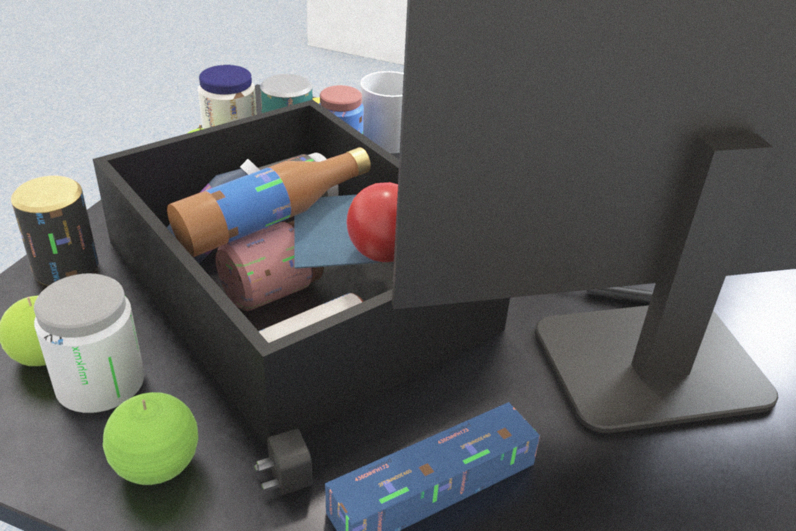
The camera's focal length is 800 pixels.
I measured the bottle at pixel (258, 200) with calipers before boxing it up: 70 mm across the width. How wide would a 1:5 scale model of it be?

14 mm

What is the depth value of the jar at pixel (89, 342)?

869 mm

